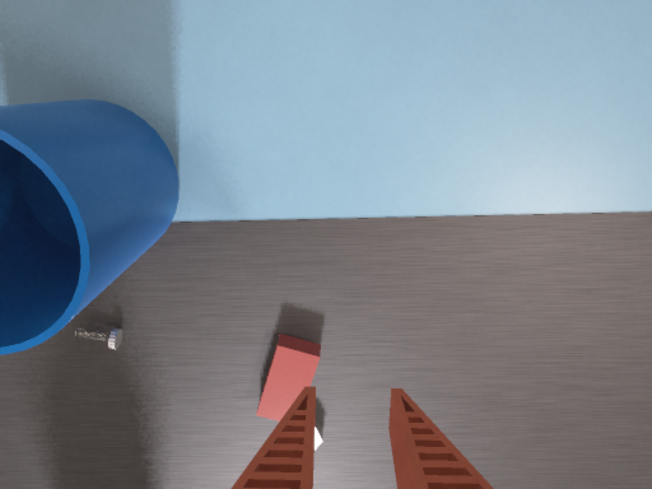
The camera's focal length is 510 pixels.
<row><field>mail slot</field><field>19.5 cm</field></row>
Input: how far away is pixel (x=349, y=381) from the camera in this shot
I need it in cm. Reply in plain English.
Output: Looks like 31 cm.
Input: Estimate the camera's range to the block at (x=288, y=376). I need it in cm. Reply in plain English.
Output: Maybe 29.3 cm.
